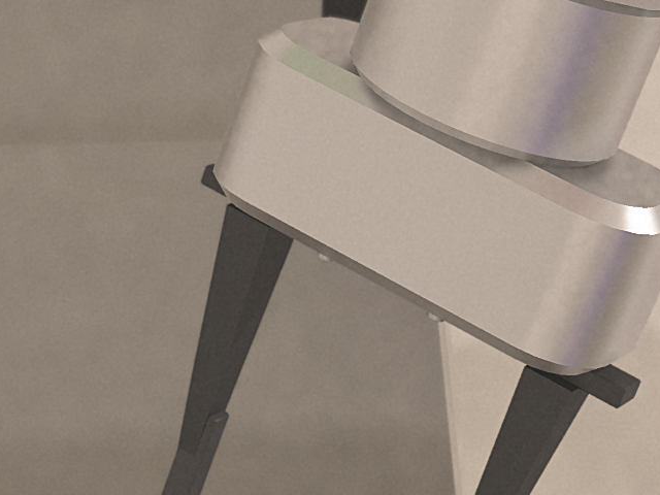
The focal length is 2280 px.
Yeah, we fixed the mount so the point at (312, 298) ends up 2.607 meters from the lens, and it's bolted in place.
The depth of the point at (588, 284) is 0.737 meters.
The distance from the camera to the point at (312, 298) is 2.607 meters.
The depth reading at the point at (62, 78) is 2.812 meters.
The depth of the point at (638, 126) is 1.478 meters.
